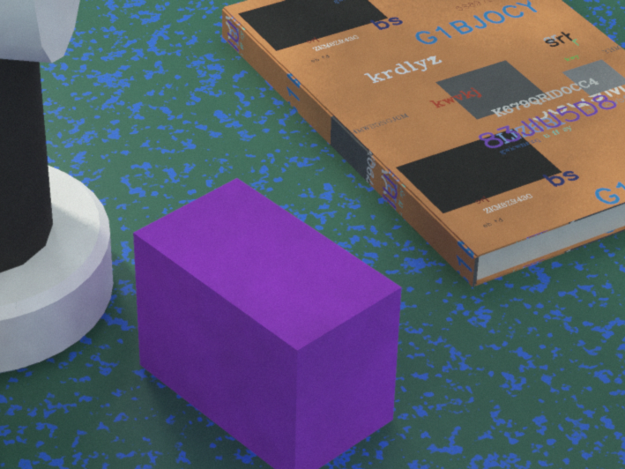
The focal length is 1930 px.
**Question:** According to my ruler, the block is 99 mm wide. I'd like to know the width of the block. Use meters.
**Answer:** The true width of the block is 0.099 m.

